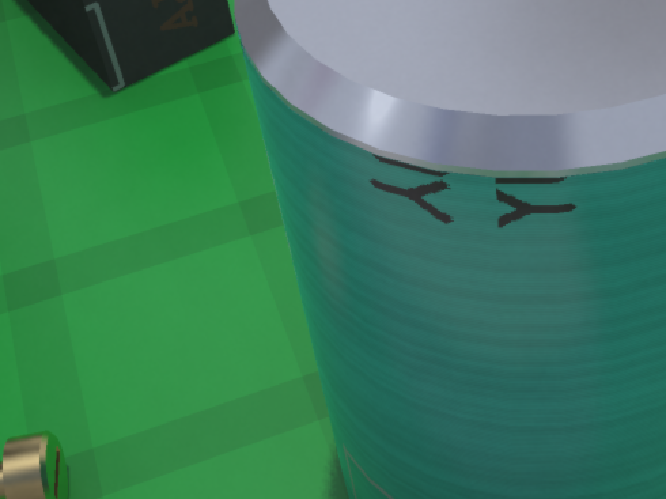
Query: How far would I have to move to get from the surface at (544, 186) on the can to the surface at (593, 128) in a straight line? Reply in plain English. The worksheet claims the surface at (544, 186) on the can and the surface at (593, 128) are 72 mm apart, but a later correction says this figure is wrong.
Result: ~8 mm
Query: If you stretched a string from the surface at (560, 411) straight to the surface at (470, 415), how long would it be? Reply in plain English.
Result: Somewhere around 12 mm.
